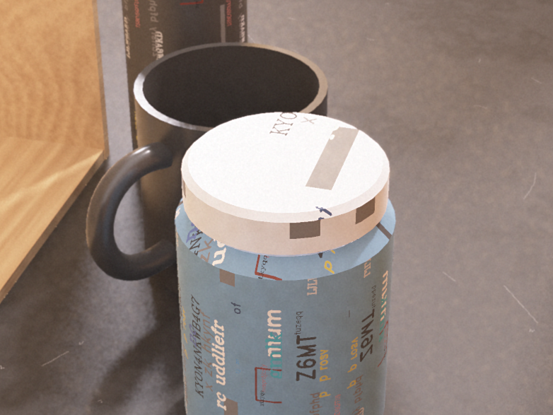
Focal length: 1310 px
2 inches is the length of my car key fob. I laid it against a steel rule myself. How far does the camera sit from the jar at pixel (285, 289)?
The z-distance from the camera to the jar at pixel (285, 289) is 14.8 inches.
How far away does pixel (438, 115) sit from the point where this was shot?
The distance from the camera to pixel (438, 115) is 24.5 inches.
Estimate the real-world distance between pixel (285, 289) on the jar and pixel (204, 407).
As the crow flies, pixel (285, 289) on the jar to pixel (204, 407) is 2.5 inches.
